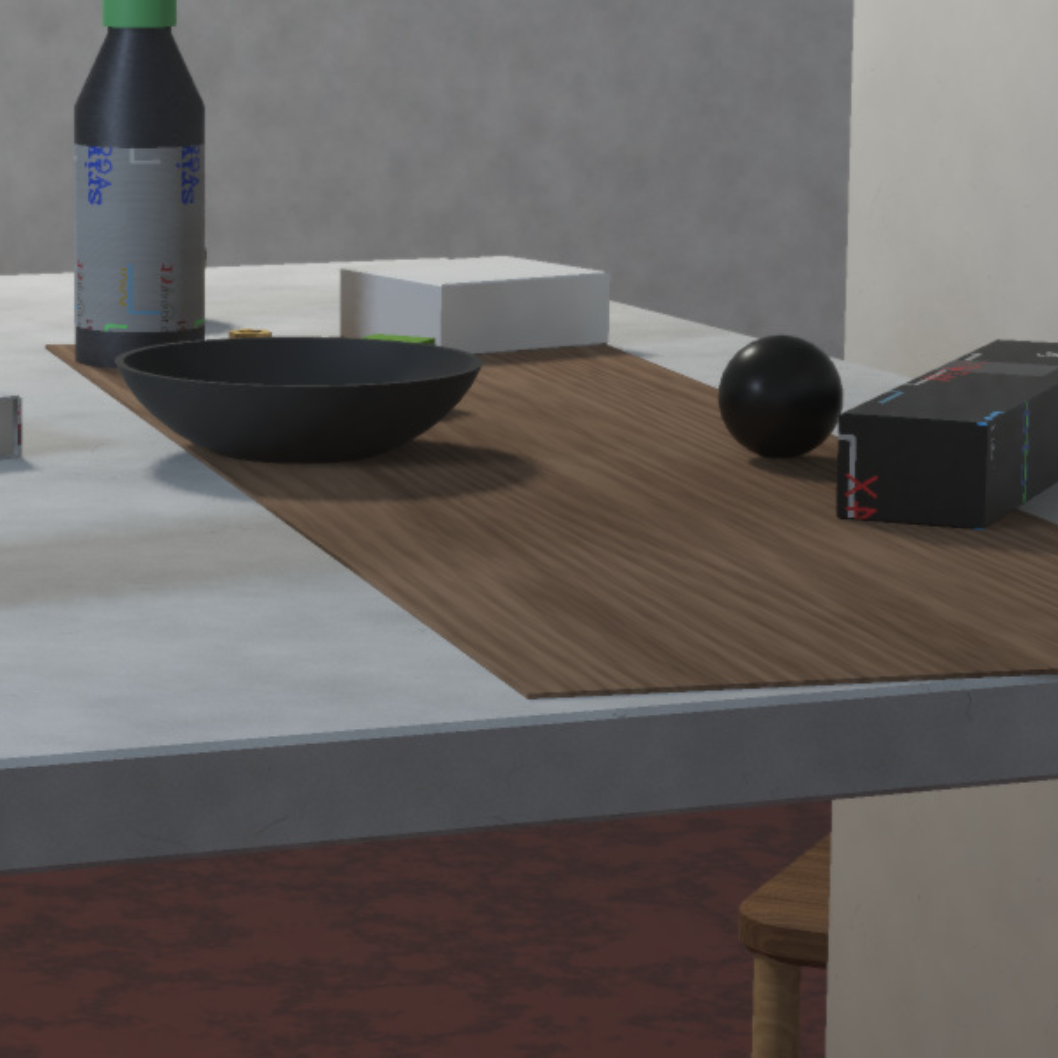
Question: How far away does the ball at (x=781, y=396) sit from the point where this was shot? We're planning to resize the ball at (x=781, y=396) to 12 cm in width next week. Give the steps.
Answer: Real span ≈ 4.2 cm
Opposite edges: (719, 397), (843, 397)
Apparent span = 843 - 719 = 124 px
Focal length ≈ 3820 px
Distance = focal length × real span / apparent span = 3820 × 4.2 / 124 = 129.4 cm
